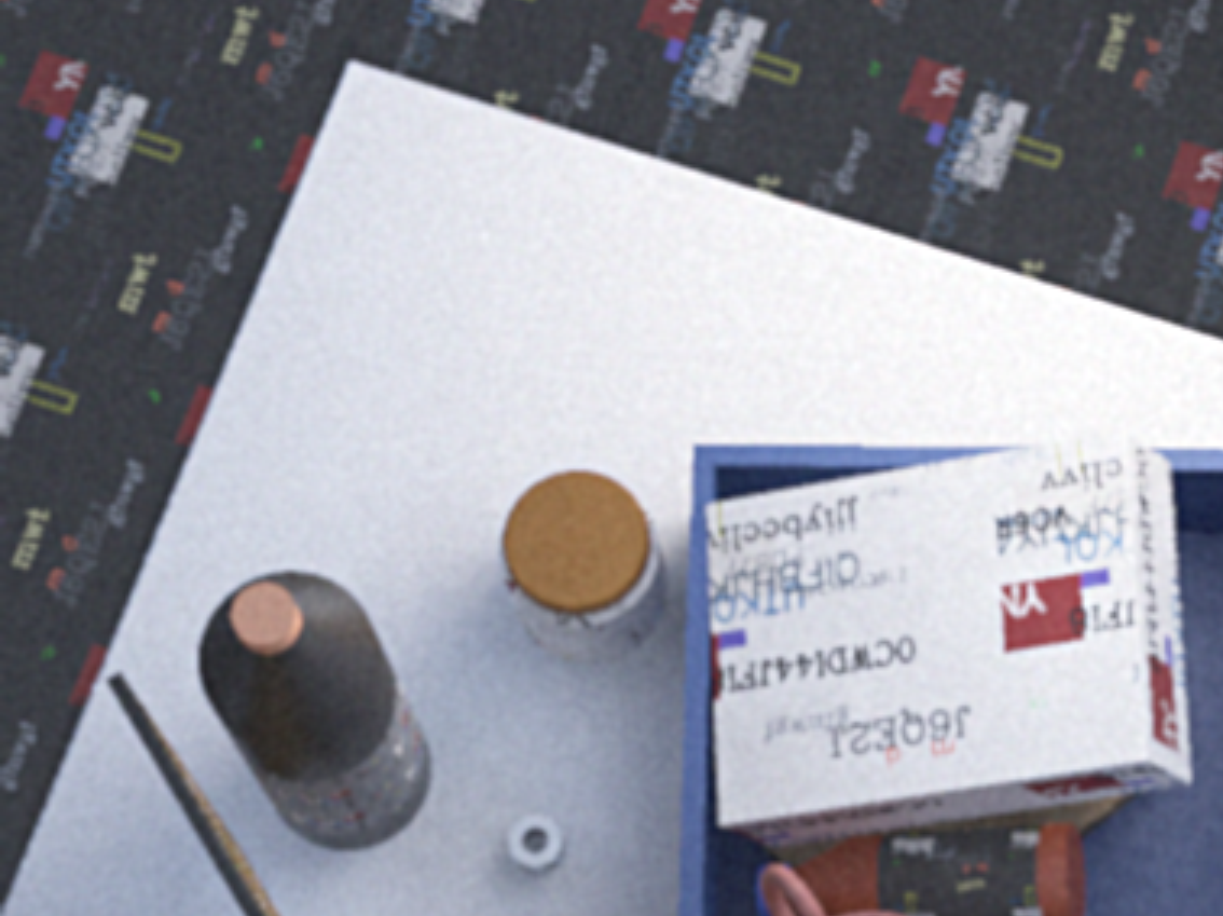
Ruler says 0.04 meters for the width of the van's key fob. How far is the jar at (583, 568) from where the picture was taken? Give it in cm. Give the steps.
Real span ≈ 8.2 cm
Edges: (508, 591), (659, 540)
Span in the image = √((659 − 508)² + (591 − 540)²) = 159 px
Focal length ≈ 4910 px
Distance = focal length × real span ÷ span in the image = 4910 × 8.2 ÷ 159 = 253.2 cm
